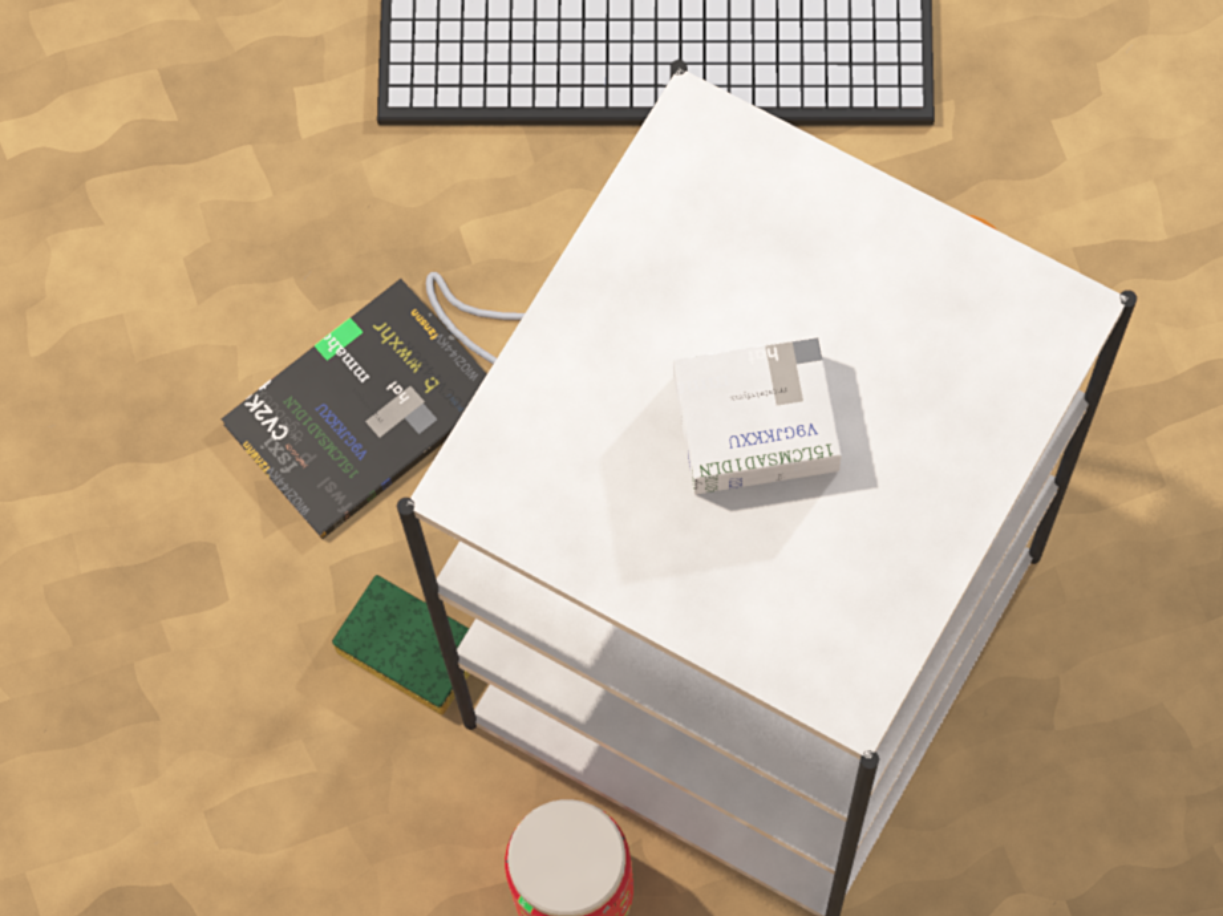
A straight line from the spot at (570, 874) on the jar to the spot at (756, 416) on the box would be 0.48 m long.
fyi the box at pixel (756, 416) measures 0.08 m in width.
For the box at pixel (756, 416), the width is 0.08 m.
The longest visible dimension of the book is 0.16 m.
